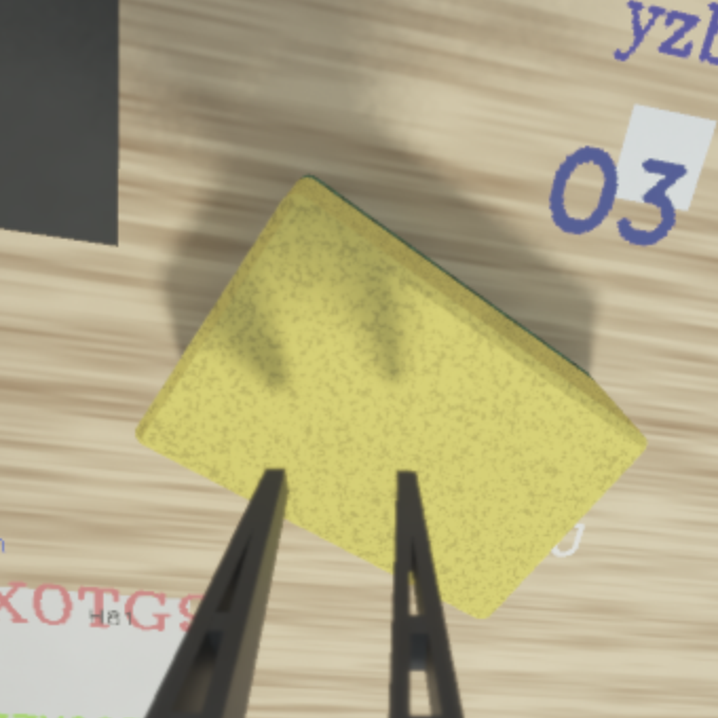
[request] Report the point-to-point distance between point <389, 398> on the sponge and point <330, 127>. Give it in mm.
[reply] 63 millimeters.
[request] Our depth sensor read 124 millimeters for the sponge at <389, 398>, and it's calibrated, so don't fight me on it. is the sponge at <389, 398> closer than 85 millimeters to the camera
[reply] No.
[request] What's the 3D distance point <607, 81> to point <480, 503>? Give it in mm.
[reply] 98 millimeters.
